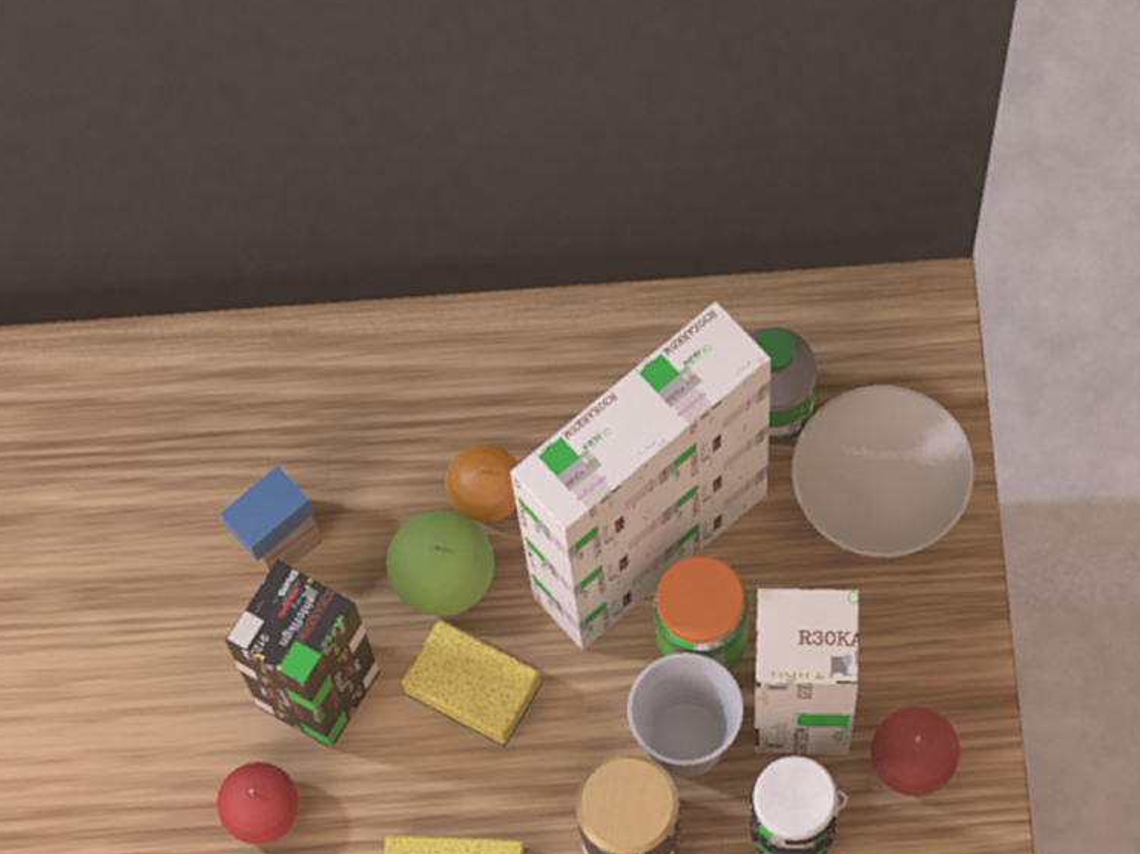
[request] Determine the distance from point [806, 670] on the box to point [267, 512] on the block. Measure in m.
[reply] 0.44 m or so.
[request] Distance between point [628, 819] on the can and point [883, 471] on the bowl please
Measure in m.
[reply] 0.37 m or so.
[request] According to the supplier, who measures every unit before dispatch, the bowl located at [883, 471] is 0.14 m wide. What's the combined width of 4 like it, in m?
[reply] That would be 0.56 m.
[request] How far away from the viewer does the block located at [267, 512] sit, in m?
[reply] That's 2.69 m.
